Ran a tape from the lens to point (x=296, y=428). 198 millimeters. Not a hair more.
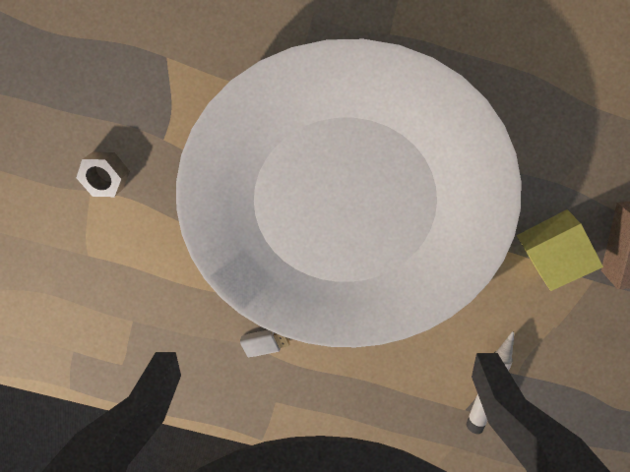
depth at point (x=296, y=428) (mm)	198
